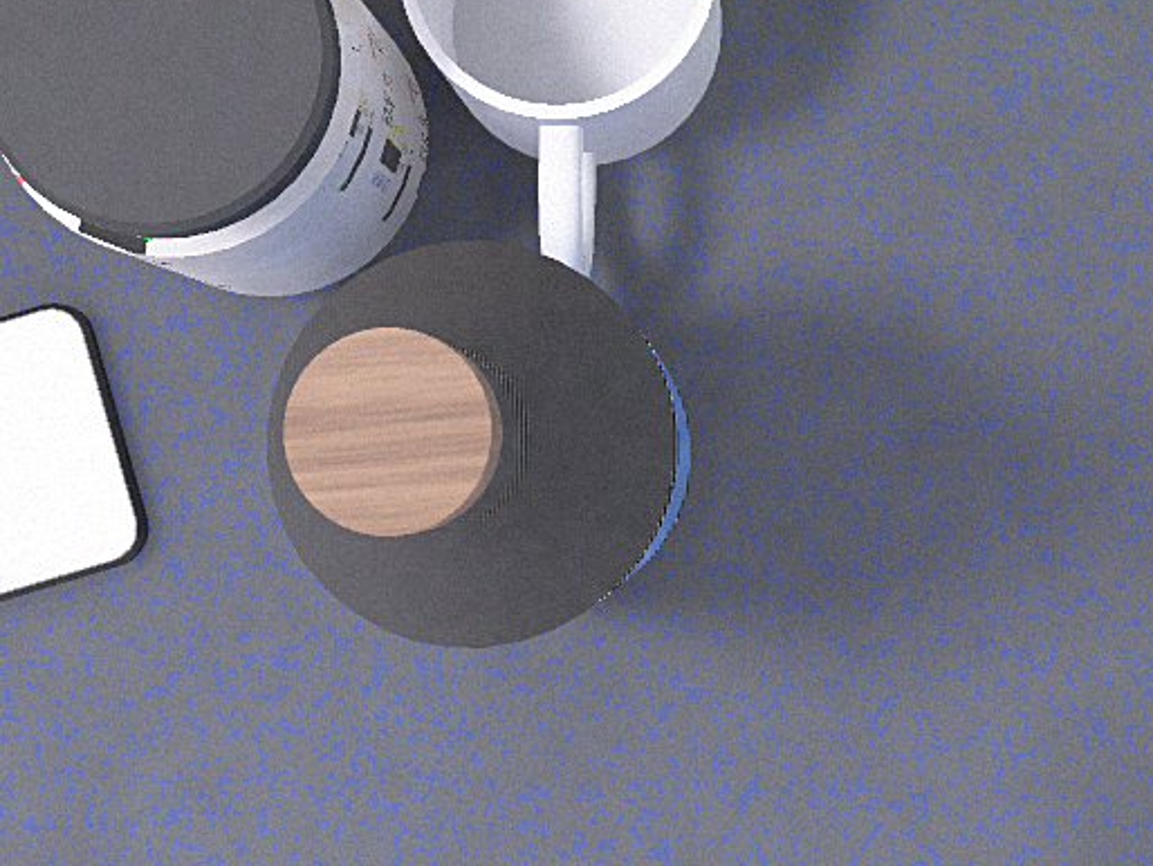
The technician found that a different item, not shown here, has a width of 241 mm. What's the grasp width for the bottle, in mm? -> 74 mm
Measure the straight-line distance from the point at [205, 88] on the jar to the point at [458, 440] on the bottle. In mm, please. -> 186 mm
